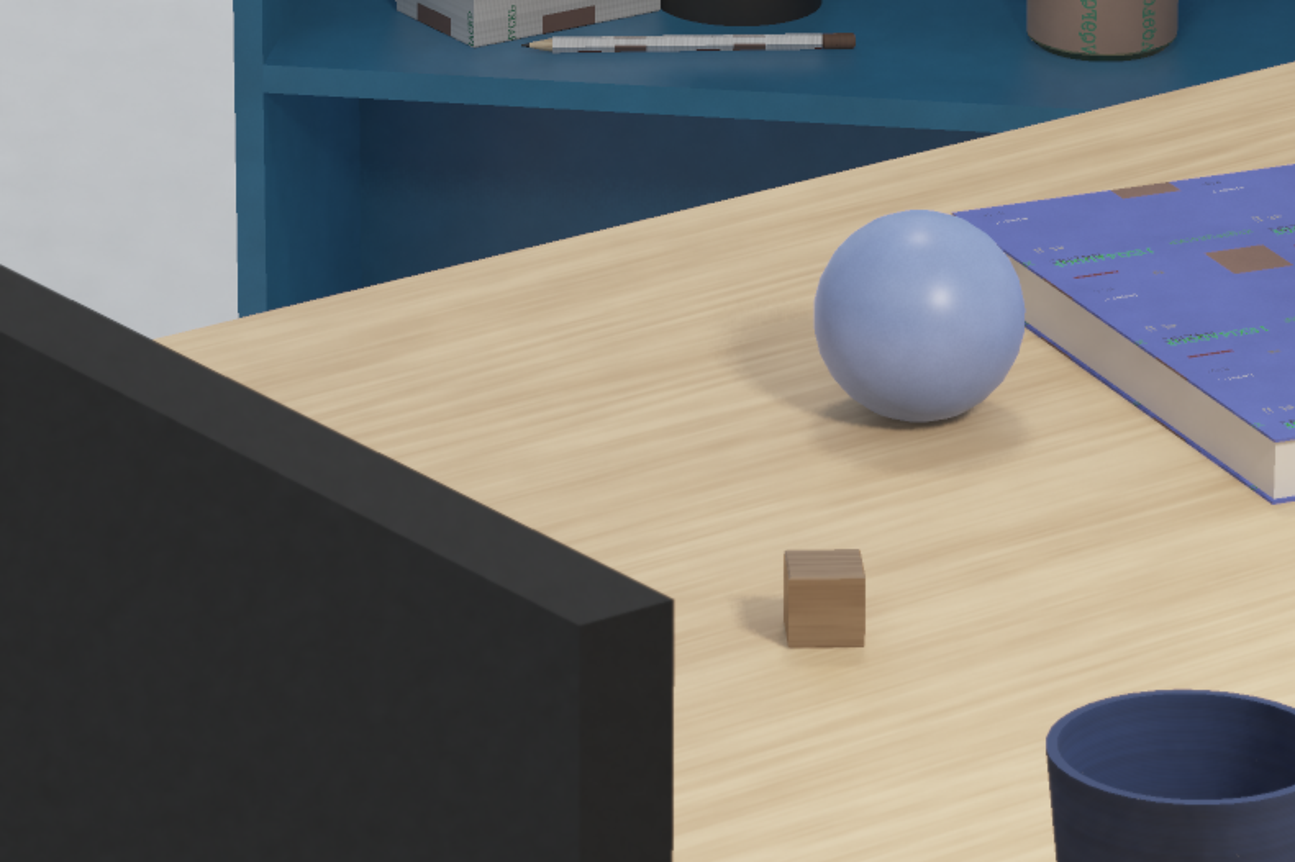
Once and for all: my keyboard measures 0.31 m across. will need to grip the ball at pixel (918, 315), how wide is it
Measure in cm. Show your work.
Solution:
Depth ≈ 258.3 cm
Endpoints: (844, 390), (994, 240)
Size in pixels = √((994 − 844)² + (390 − 240)²) = 212 px
Focal length ≈ 8260 px
Actual size = depth × size in pixels / focal length = 258.3 × 212 / 8260 = 6.6 cm
